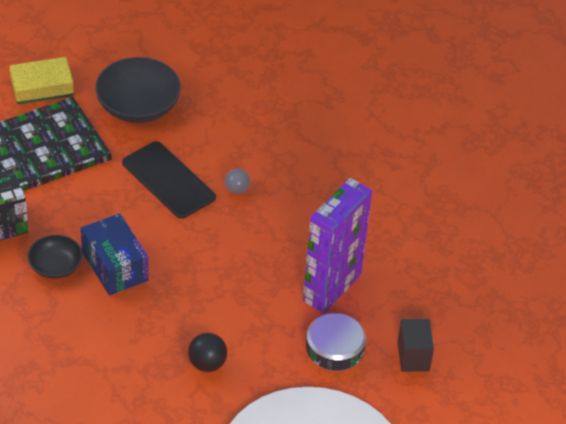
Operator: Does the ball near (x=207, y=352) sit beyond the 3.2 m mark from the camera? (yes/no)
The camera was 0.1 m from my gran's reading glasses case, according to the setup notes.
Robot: no
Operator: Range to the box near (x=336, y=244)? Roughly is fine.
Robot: 2.6 m
